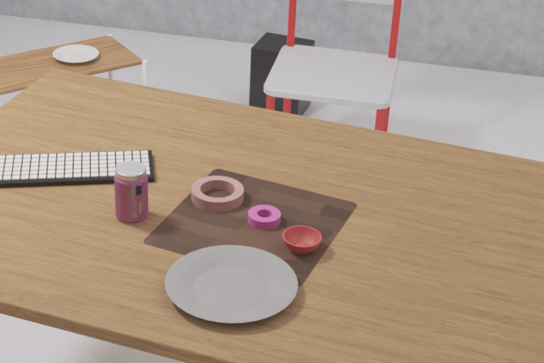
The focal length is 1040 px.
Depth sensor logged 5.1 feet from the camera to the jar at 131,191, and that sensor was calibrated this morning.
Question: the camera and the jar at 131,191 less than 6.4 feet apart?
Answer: yes

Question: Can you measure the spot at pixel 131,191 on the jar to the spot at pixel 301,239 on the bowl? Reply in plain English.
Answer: The spot at pixel 131,191 on the jar and the spot at pixel 301,239 on the bowl are 0.9 feet apart.

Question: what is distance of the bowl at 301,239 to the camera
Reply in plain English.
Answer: The distance between the lens and the bowl at 301,239 is 5.1 feet.

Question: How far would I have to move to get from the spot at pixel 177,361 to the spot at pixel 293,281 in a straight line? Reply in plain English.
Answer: The 3D distance between the spot at pixel 177,361 and the spot at pixel 293,281 comes to 2.6 feet.

